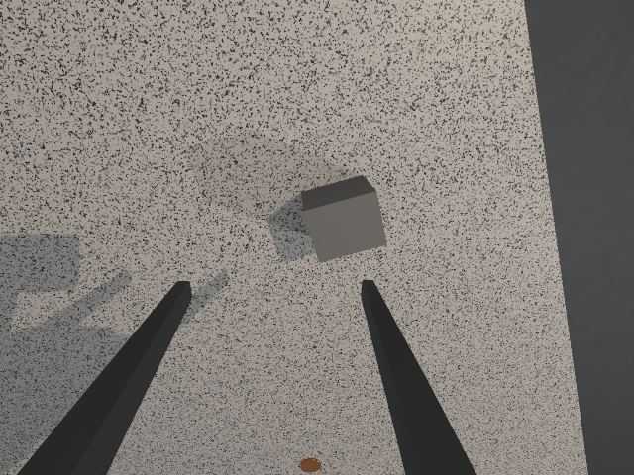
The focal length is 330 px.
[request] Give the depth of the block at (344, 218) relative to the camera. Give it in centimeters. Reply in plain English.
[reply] About 20.5cm from the camera.
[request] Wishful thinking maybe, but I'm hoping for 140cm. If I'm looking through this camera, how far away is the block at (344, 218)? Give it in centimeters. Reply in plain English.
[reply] Its depth is about 20.5cm.
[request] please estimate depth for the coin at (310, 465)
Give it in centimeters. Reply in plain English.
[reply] 36.5cm from the camera.
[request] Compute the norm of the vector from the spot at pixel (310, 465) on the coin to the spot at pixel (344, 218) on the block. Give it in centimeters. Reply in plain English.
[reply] Estimated: 31cm.
